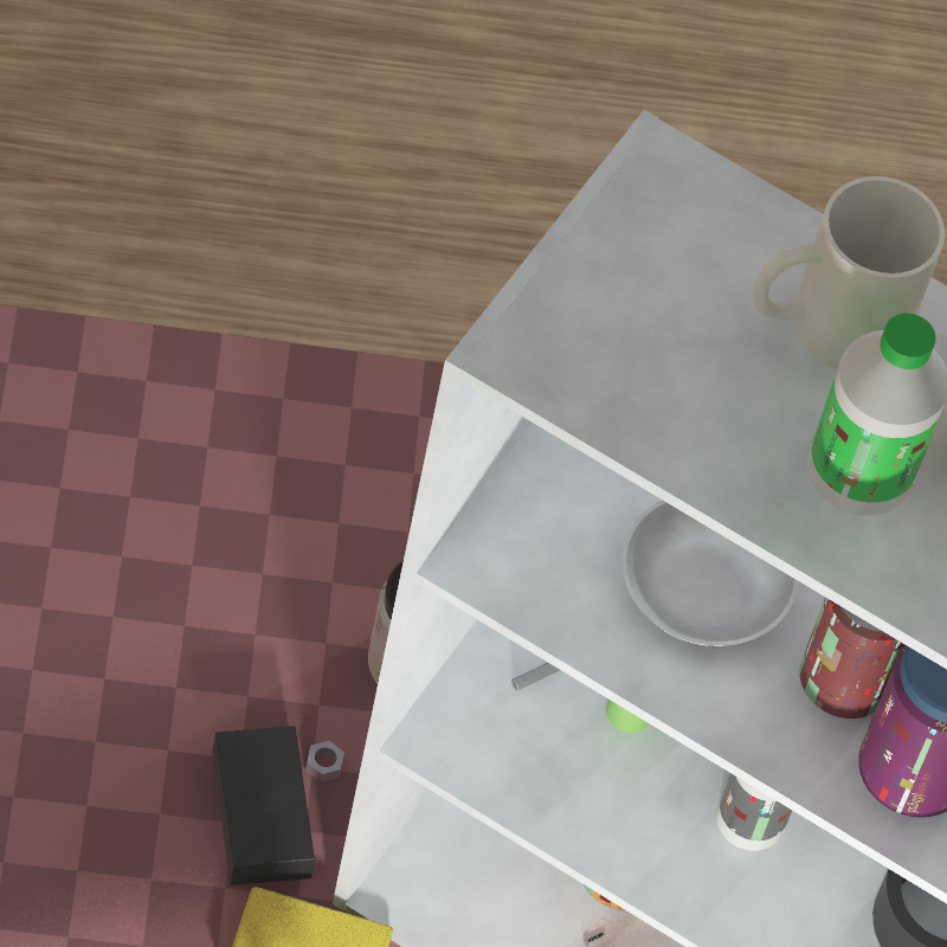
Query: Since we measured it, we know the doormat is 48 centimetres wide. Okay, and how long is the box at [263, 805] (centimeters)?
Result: 12 cm
